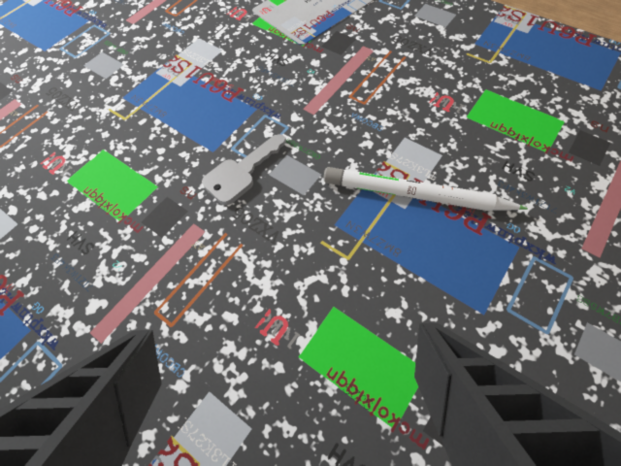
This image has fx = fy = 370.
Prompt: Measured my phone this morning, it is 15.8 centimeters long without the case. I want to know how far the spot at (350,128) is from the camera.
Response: Approx. 20.4 centimeters

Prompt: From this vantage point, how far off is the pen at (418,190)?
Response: Approx. 17.5 centimeters

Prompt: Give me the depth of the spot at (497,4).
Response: Approx. 24.7 centimeters

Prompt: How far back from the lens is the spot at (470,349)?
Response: Approx. 8 centimeters

